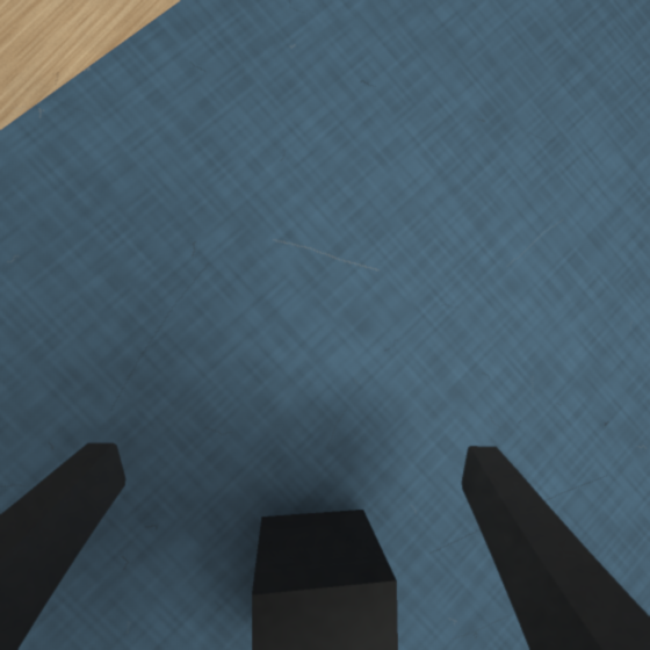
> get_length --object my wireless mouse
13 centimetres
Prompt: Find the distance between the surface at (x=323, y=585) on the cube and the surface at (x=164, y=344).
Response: 9.3 centimetres

